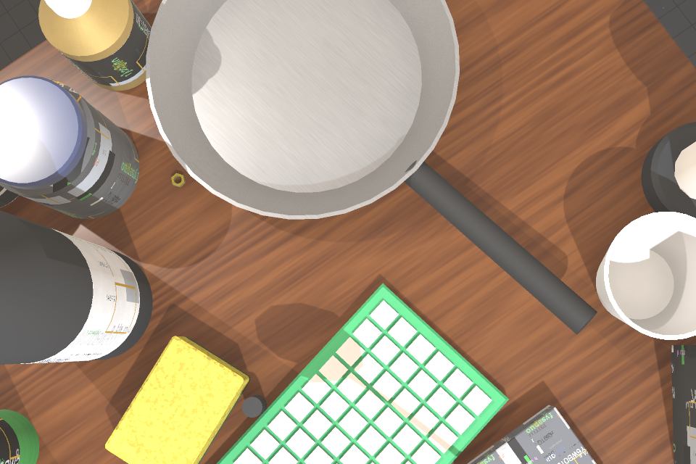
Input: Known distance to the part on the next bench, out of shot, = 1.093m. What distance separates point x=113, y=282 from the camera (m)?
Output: about 0.646m
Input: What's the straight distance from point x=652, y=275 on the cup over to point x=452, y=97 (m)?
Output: about 0.208m
